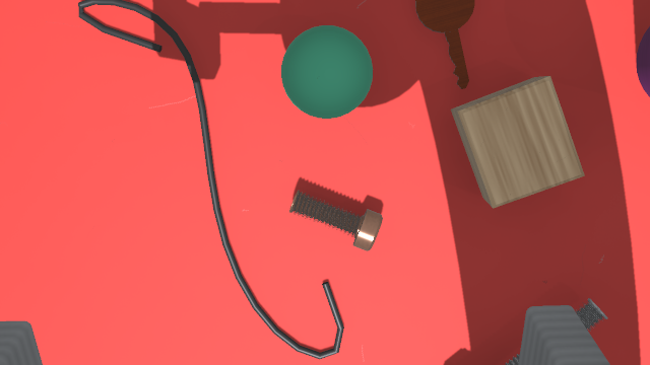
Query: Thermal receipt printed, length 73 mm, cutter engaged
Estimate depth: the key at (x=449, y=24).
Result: Roughly 262 mm from the viewpoint.
